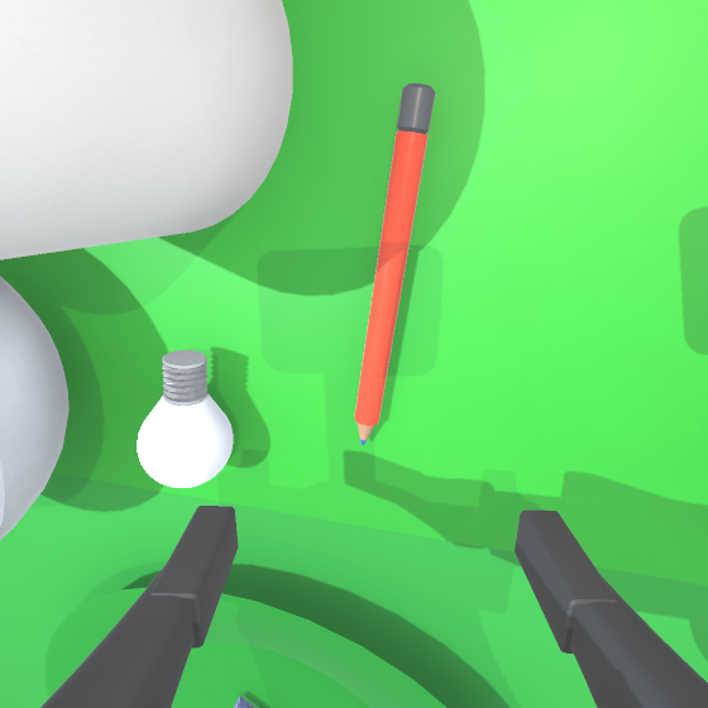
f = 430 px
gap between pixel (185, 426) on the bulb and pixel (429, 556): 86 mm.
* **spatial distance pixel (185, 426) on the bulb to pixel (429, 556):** 86 mm.
